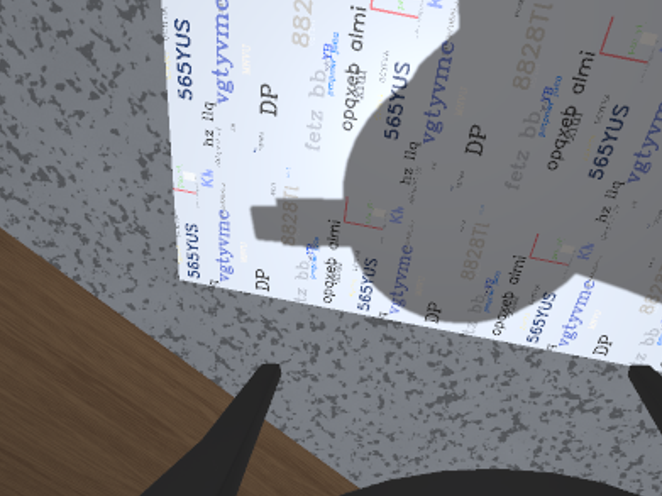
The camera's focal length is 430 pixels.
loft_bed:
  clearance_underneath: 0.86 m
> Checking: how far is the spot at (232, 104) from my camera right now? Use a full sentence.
The camera is separated from the spot at (232, 104) by 0.182 m.
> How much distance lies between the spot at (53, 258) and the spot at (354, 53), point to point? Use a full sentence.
Measured point to point, the spot at (53, 258) and the spot at (354, 53) are 0.179 m apart.
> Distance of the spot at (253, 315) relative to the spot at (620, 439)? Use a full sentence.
The straight-line distance between the spot at (620, 439) and the spot at (253, 315) is 0.207 m.
